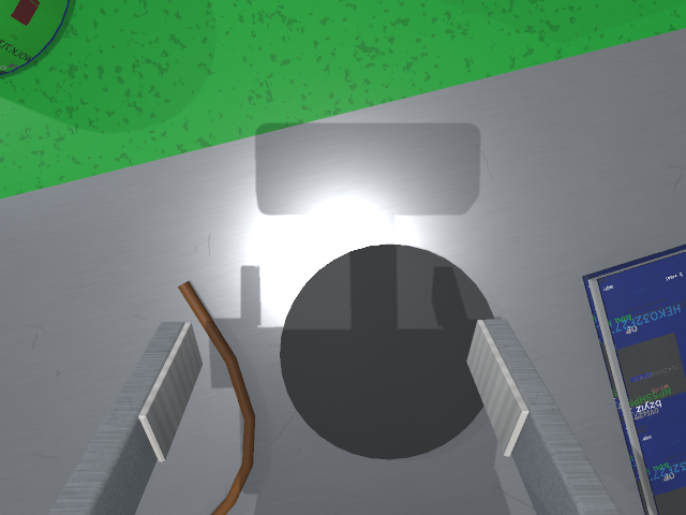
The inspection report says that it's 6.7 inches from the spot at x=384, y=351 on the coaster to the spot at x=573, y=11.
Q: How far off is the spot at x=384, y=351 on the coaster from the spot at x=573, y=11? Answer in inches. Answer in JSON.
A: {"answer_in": 6.7}
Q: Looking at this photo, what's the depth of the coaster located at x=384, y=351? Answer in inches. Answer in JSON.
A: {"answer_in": 6.6}
